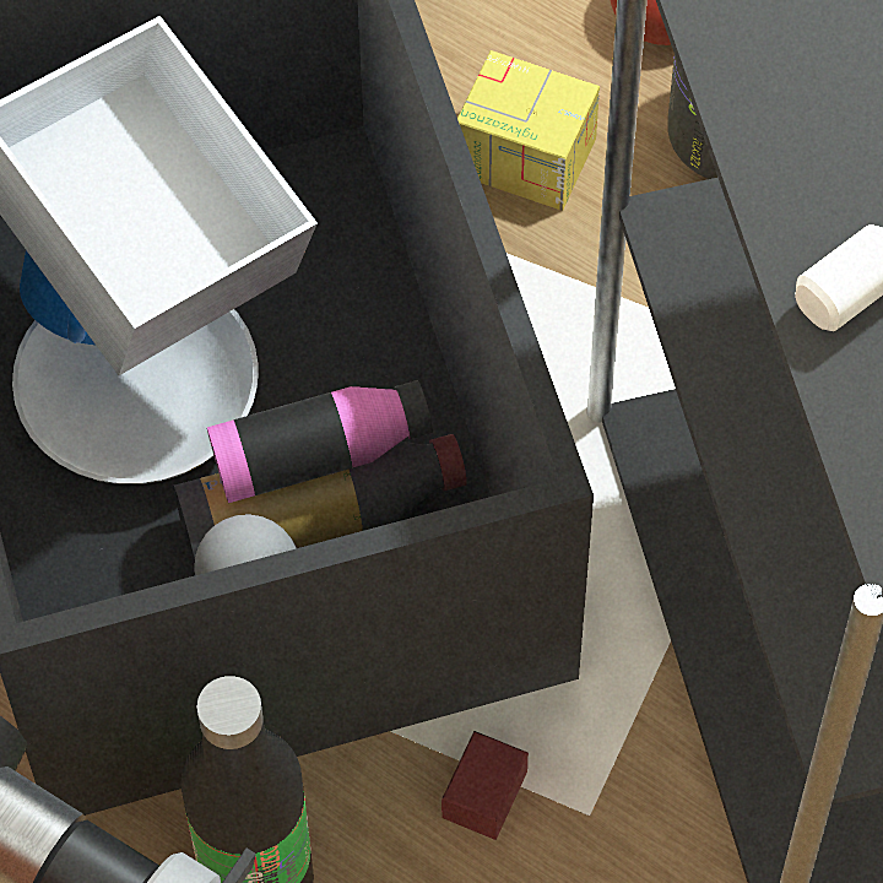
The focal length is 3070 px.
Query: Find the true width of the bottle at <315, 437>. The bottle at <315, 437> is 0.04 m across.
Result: 0.04 m
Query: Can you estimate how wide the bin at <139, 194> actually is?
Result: 0.12 m
